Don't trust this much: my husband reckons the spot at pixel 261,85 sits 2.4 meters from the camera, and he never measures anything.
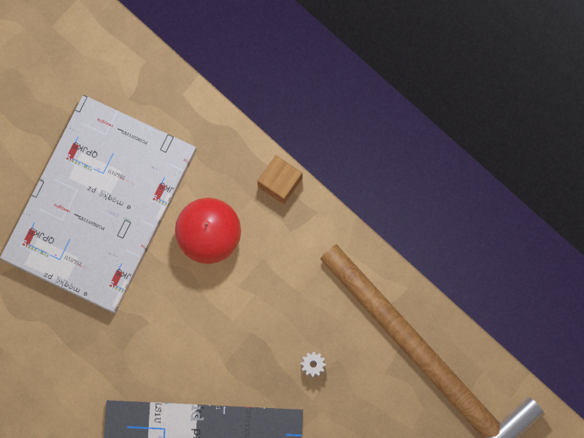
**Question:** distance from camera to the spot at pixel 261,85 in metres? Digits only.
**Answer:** 3.14

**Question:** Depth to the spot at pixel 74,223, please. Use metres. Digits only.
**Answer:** 2.13

